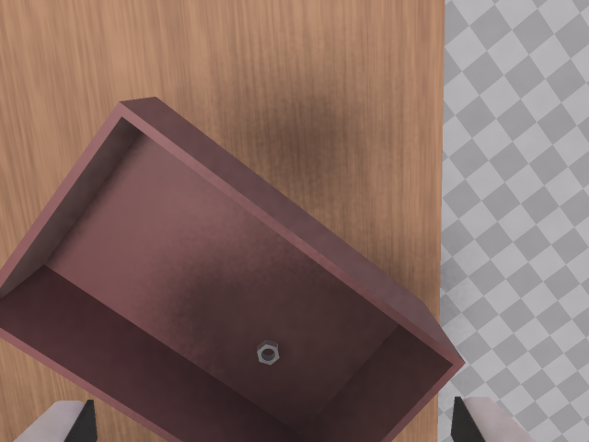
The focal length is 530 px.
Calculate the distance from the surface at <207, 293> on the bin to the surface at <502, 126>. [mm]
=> The distance from the surface at <207, 293> on the bin to the surface at <502, 126> is 154 millimetres.
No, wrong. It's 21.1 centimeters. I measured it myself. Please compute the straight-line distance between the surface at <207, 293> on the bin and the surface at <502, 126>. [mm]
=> Straight-line distance, the surface at <207, 293> on the bin to the surface at <502, 126>: 211 millimetres.
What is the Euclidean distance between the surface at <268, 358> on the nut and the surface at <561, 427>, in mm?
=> A string stretched from the surface at <268, 358> on the nut to the surface at <561, 427> would measure 222 millimetres.
